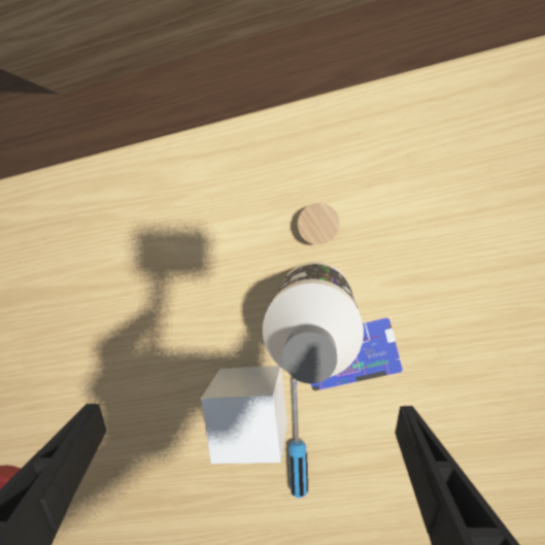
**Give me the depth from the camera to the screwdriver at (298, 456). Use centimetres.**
Roughly 35.8 cm from the viewpoint.

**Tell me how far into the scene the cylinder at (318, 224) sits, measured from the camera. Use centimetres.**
31.1 cm from the camera.

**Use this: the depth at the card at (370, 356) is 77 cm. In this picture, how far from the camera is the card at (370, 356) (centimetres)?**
It's 77 cm away.

